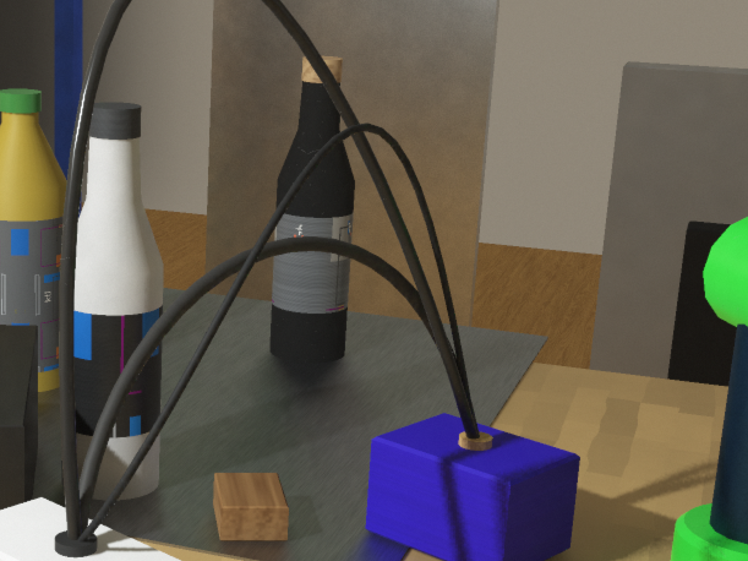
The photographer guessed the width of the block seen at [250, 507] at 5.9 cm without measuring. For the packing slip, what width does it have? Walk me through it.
Distance ~ 86.8 cm
Edge pixels: (213, 507), (288, 507)
Span in the image = 288 - 213 = 75 px
Focal length ~ 1540 px
Actual span = distance * span in the image / focal length = 86.8 * 75 / 1540 = 4.2 cm
